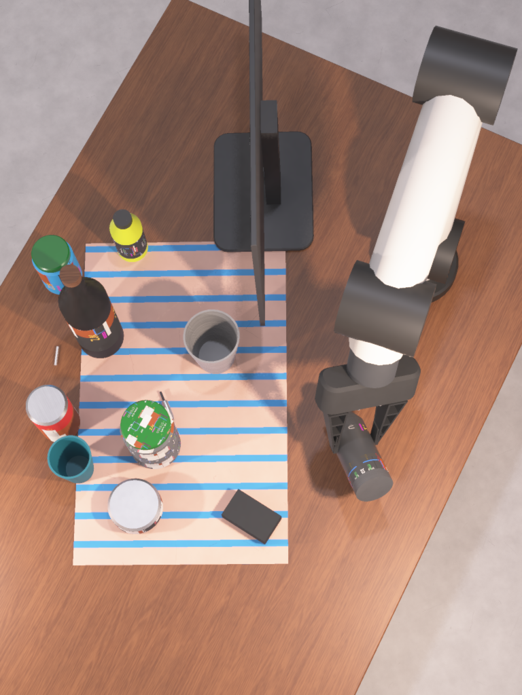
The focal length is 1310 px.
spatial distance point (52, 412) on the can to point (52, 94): 4 ft
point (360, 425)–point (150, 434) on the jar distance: 1 ft
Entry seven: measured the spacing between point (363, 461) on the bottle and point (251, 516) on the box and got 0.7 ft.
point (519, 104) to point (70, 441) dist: 4.6 ft
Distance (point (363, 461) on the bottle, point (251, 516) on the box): 0.7 ft
